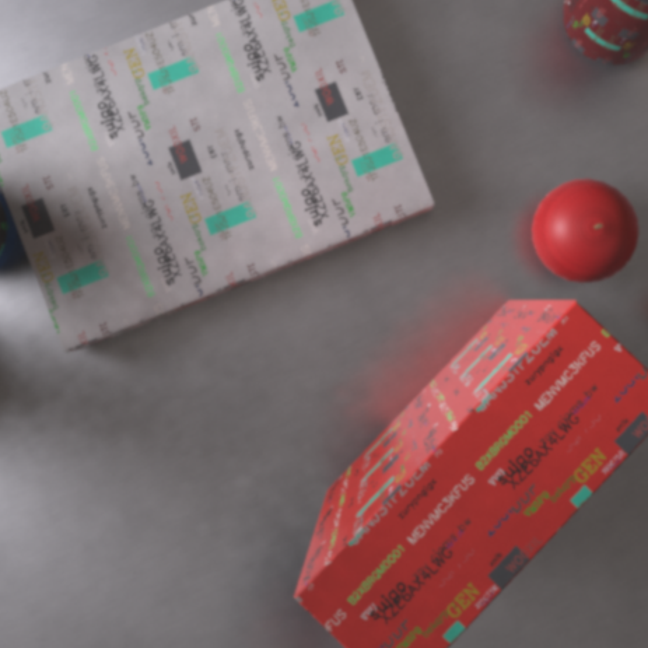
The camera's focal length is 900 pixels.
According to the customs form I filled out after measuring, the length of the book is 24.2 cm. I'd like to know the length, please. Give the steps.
True size = 24.2 cm (from the question)
There's nothing to calculate: the length is 24.2 cm.
